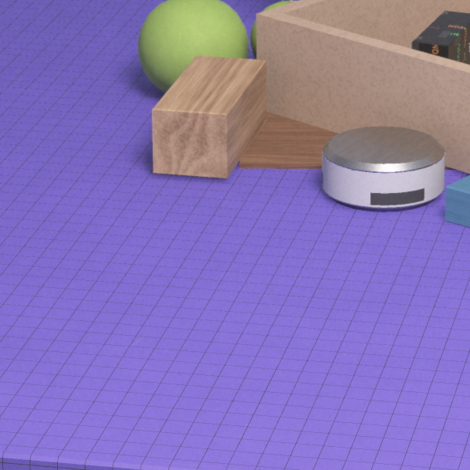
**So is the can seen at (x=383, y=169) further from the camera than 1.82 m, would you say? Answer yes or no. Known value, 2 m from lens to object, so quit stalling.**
yes

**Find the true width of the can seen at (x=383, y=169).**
0.09 m

